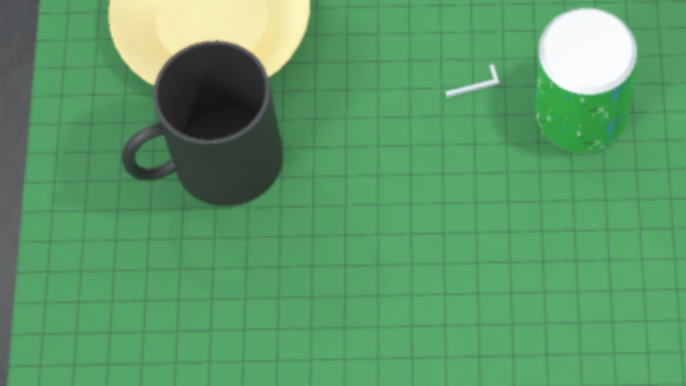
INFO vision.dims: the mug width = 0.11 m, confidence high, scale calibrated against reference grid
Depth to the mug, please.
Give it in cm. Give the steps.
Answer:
Physical size = 11.0 cm (from the question)
Opposite edges: (154, 100), (282, 144)
Size in pixels = √((282 - 154)² + (144 - 100)²) = 135 px
Focal length ≈ 2000 px
Depth = focal length · physical size / size in pixels = 2000 · 11.0 / 135 = 163.0 cm
